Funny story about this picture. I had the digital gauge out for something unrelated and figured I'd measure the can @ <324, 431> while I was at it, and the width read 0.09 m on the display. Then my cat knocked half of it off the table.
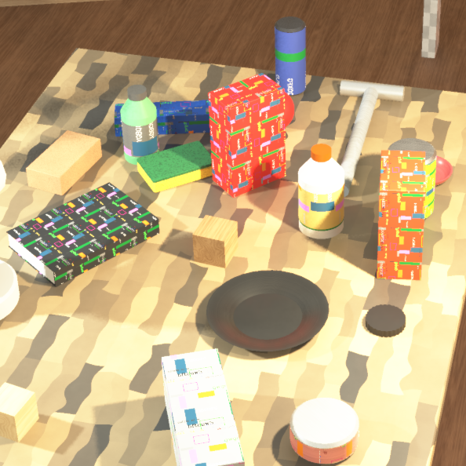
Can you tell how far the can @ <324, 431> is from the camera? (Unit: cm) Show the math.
Real span = 9.0 cm, as given
Edge pixels: (290, 431), (358, 431)
Span in the image = 358 − 290 = 68 px
Focal length ≈ 1350 px
Depth = focal length × real span / span in the image = 1350 × 9.0 / 68 = 178.7 cm
